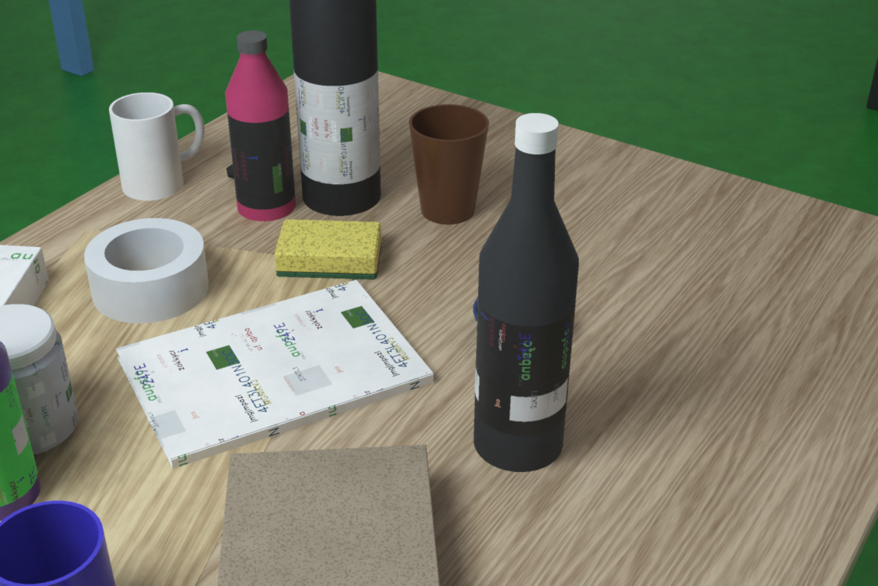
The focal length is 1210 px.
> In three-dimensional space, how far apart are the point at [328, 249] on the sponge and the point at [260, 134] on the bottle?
roughly 14.7 cm
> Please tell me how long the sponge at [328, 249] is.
roughly 10.5 cm
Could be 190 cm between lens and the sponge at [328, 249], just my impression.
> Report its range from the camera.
roughly 121.2 cm
